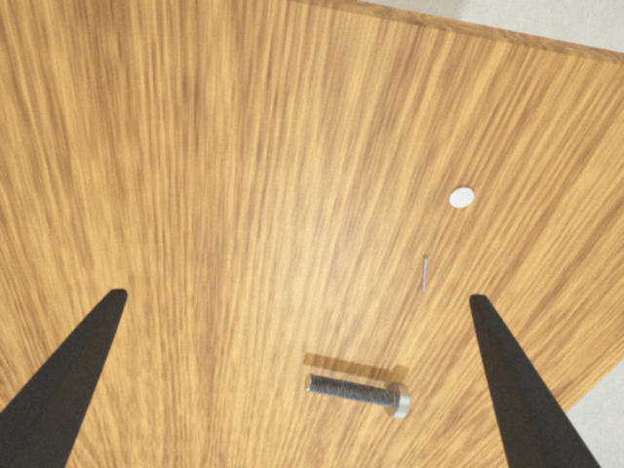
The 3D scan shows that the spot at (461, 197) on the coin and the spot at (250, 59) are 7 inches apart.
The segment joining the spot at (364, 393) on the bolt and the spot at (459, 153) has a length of 11 inches.
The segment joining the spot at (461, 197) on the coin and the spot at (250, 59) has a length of 7 inches.
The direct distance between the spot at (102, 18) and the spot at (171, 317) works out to 10 inches.
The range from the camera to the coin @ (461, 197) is 13 inches.
